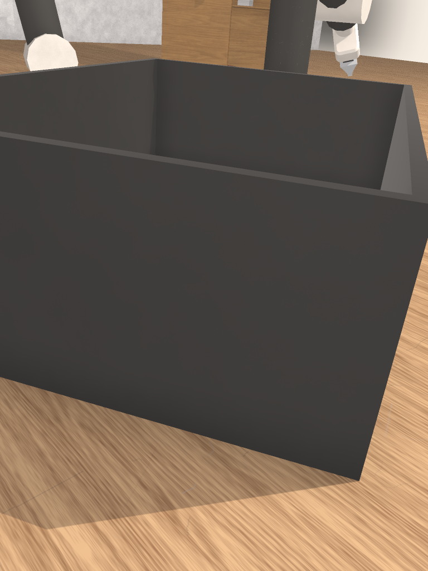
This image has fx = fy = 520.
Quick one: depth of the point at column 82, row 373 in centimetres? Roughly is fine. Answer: Close to 34 centimeters.
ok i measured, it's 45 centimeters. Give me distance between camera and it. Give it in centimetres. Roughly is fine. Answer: The depth is 45 centimeters.
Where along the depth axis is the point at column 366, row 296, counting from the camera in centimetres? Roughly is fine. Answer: 34 centimeters from the camera.
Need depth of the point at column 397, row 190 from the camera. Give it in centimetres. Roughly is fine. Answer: 48 centimeters.
